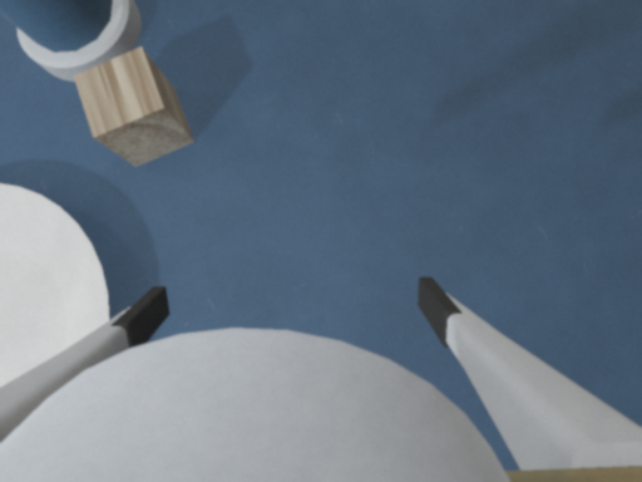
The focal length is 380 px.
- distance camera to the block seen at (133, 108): 23.7 cm
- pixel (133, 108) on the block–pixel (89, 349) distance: 18.7 cm
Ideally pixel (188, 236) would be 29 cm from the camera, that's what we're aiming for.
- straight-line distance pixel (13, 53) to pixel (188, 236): 22.2 cm
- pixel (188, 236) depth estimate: 26.8 cm
